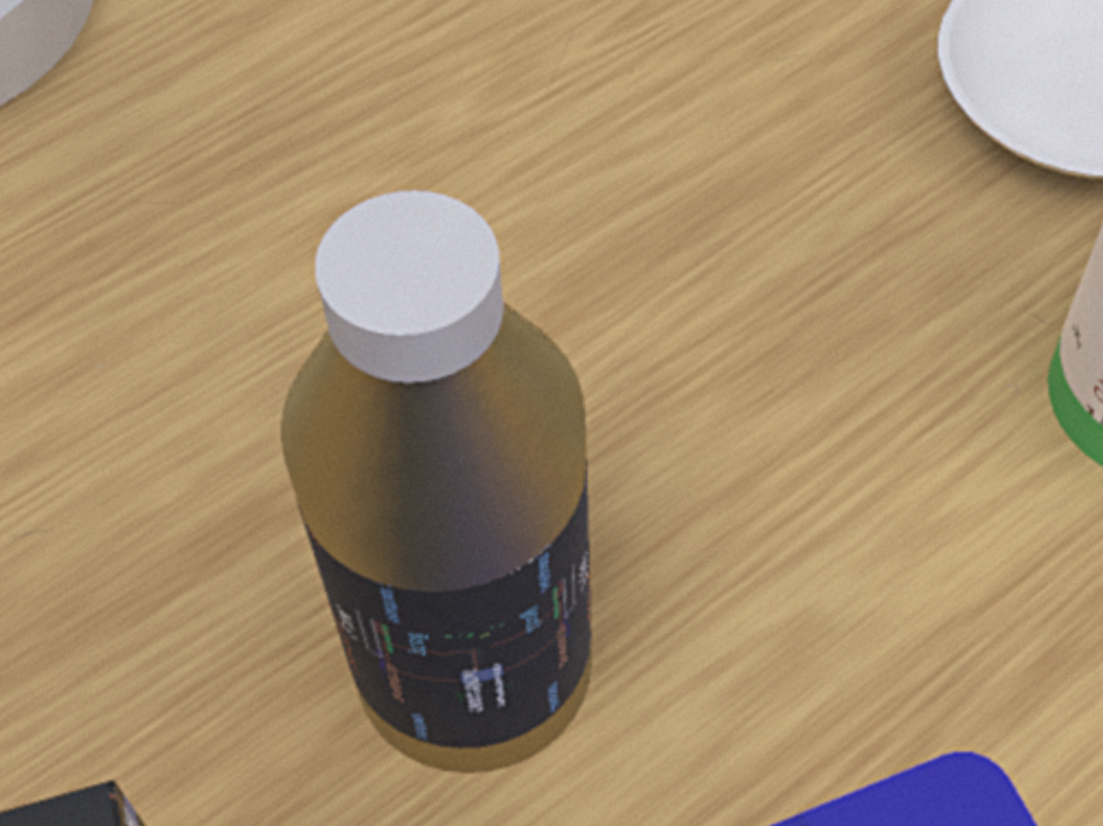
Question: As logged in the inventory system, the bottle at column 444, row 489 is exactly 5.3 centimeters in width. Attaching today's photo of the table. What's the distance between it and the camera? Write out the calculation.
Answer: Real size ≈ 5.3 cm (given)
Edge pixels: (294, 486), (585, 477)
Apparent size = √((585 - 294)² + (486 - 477)²) = 291 px
Focal length ≈ 1660 px
Distance = focal length · real size / apparent size = 1660 · 5.3 / 291 = 30.2 cm
